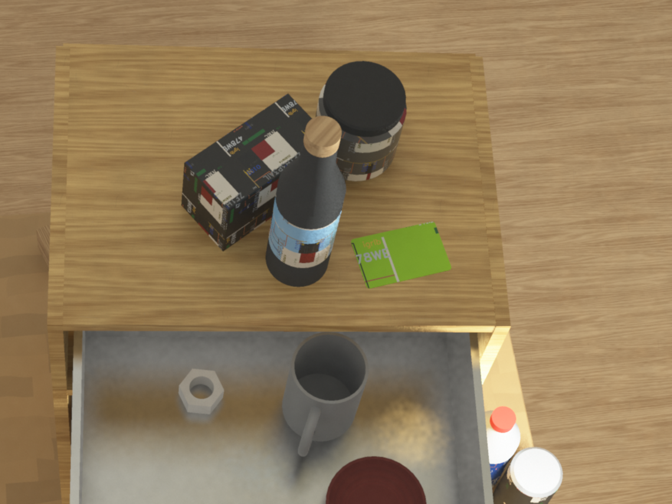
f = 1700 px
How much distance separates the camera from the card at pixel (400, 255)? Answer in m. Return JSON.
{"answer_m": 1.62}

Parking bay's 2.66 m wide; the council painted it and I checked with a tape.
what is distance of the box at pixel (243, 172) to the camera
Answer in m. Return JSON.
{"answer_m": 1.55}

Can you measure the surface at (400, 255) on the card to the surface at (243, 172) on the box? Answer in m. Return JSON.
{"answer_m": 0.18}

